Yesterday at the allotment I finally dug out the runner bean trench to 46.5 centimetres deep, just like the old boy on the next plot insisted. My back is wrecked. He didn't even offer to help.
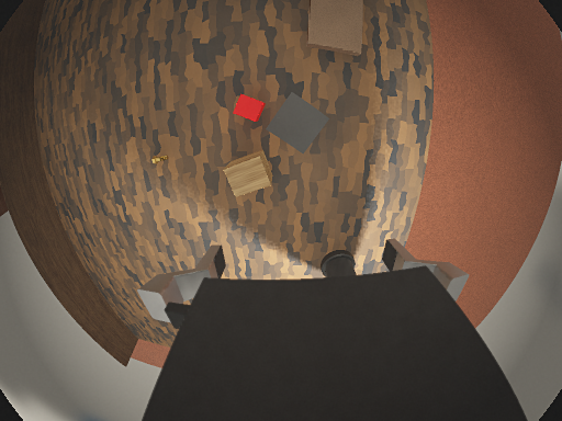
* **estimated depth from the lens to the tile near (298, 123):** 36 centimetres
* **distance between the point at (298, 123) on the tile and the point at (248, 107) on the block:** 9.9 centimetres
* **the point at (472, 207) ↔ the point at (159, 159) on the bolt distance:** 216.2 centimetres
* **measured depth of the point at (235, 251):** 49.8 centimetres
